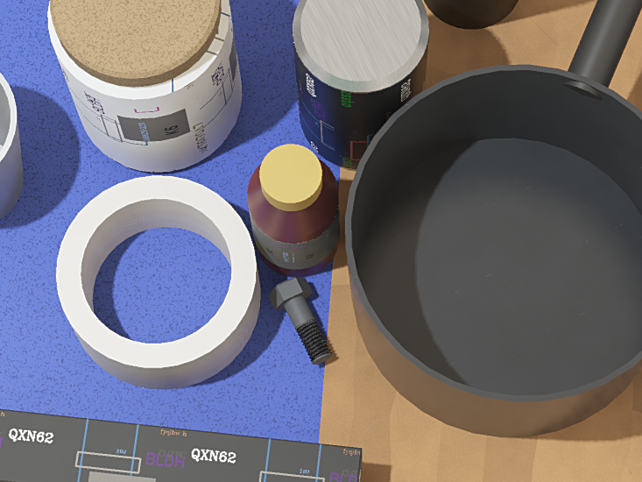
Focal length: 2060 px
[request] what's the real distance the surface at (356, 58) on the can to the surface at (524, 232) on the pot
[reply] 15.6 cm
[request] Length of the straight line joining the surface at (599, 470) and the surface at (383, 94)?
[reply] 22.6 cm
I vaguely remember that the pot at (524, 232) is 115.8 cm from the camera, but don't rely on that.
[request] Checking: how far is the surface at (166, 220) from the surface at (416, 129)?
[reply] 14.2 cm
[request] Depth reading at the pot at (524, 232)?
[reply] 108.5 cm
